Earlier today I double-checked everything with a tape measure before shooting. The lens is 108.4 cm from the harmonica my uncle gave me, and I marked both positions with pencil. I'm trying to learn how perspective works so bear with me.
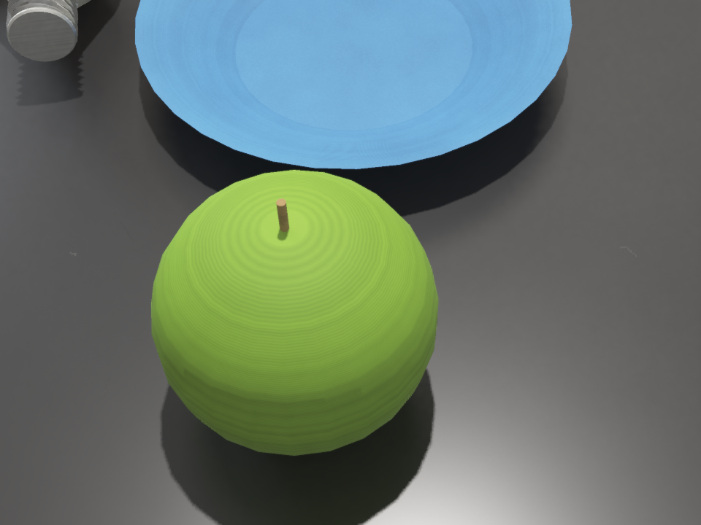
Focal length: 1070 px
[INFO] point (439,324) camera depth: 34.6 cm.
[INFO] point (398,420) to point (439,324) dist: 3.8 cm.
